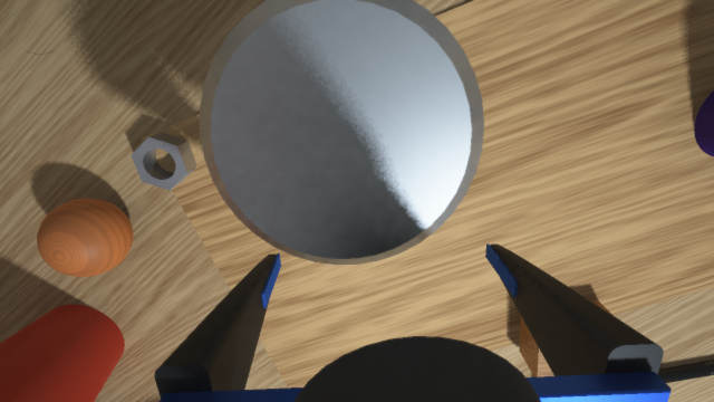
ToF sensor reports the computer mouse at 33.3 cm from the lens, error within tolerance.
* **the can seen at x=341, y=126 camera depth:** 8.2 cm
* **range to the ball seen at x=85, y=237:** 18.8 cm
